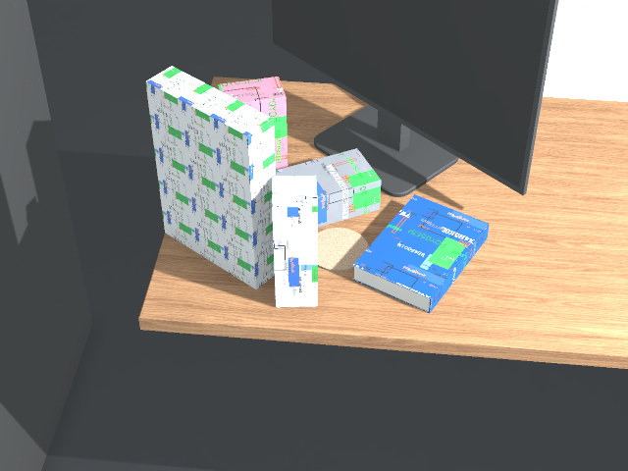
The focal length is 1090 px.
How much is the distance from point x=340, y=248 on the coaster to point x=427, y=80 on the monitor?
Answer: 1 foot
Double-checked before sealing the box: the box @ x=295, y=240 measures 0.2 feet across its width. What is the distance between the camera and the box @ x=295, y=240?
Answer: 5.1 feet
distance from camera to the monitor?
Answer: 5.7 feet
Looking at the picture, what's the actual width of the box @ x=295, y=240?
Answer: 0.2 feet
